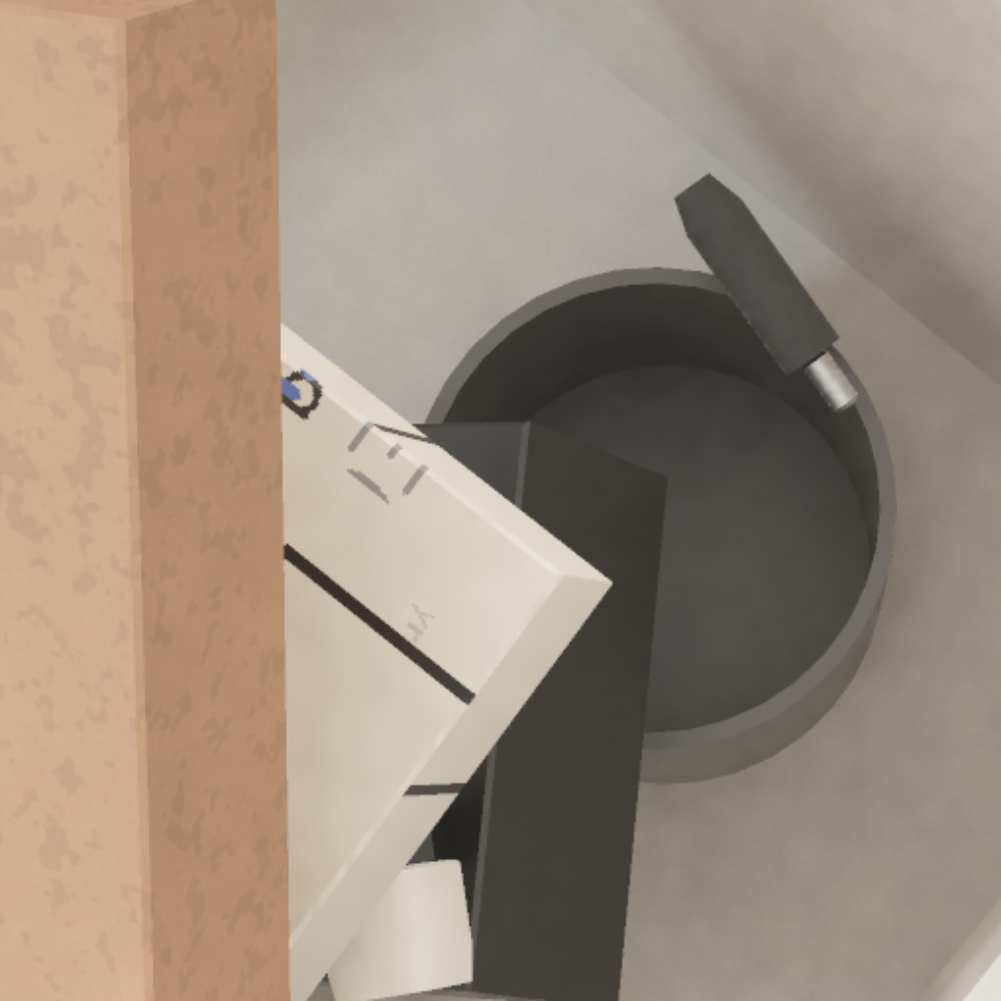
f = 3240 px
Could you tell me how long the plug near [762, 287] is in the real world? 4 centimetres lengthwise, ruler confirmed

Along its longest axis, the plug near [762, 287] measures 4 centimetres.

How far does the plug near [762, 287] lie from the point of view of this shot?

Measured from the camera, the plug near [762, 287] is 48 centimetres away.

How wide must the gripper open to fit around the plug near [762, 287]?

The true width of the plug near [762, 287] is 1 centimetre.

